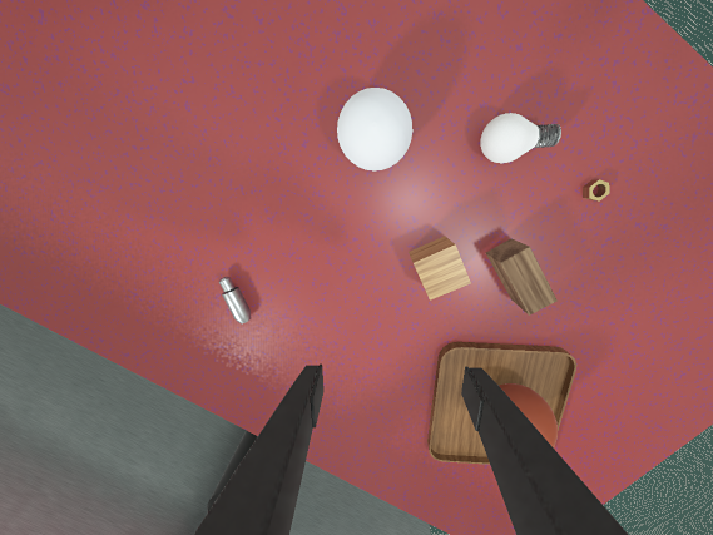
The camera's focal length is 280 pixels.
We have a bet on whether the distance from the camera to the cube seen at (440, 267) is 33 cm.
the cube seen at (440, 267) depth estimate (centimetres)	23
